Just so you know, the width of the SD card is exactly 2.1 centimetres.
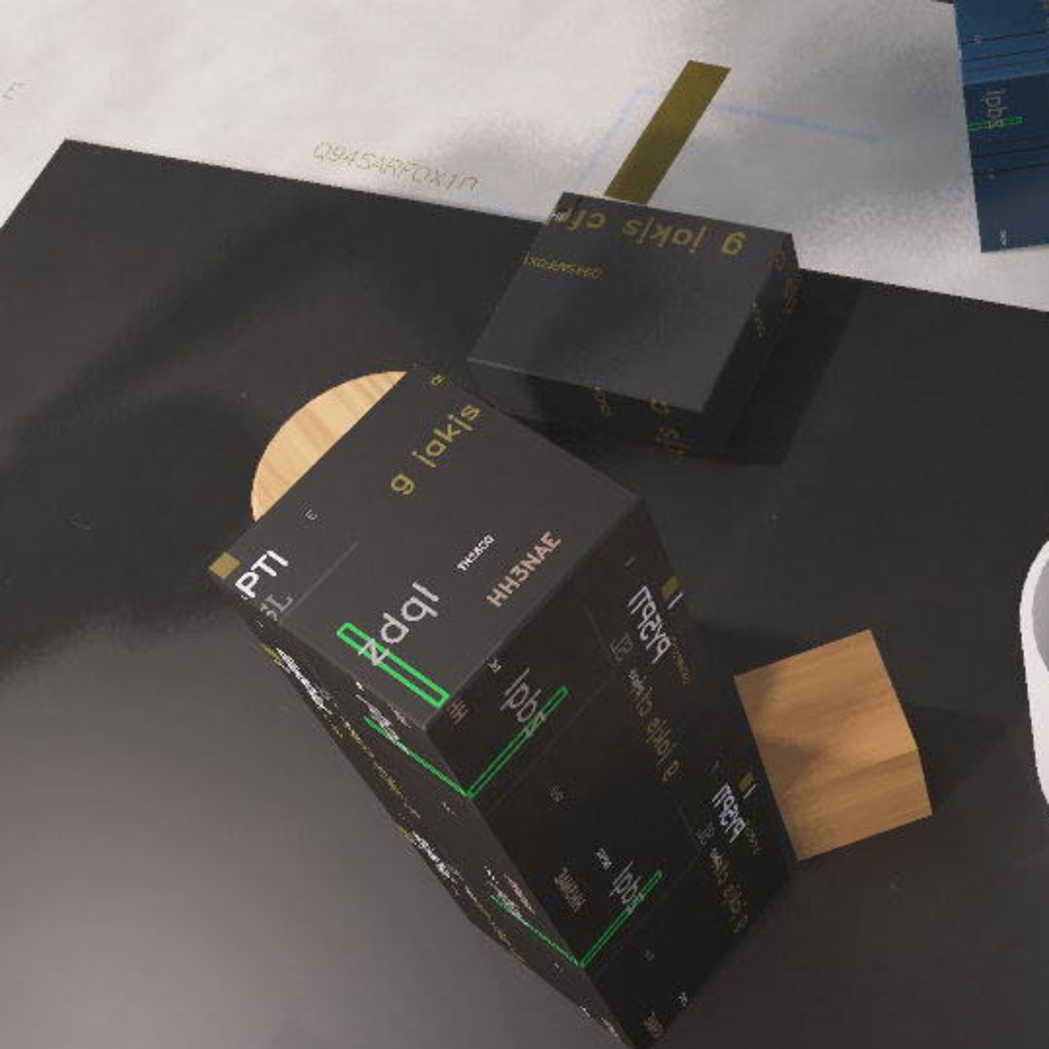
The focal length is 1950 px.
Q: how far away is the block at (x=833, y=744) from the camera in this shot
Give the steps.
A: Real size ≈ 4.1 cm
Endpoints: (765, 769), (904, 720)
Apparent size = √((904 - 765)² + (769 - 720)²) = 147 px
Depth = focal length × real size / apparent size = 1950 × 4.1 / 147 = 54.4 cm
